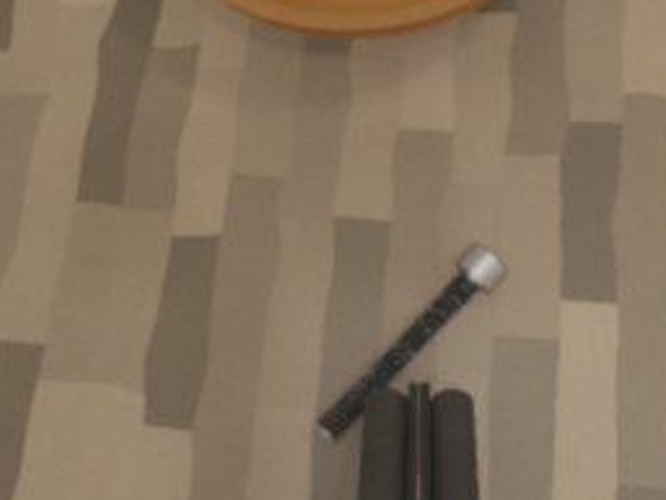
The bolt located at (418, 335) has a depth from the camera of 153 mm.
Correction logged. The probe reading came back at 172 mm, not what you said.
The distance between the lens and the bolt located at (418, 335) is 172 mm.
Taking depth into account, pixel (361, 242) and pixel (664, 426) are 75 mm apart.
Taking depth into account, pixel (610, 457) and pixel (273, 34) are 123 mm apart.
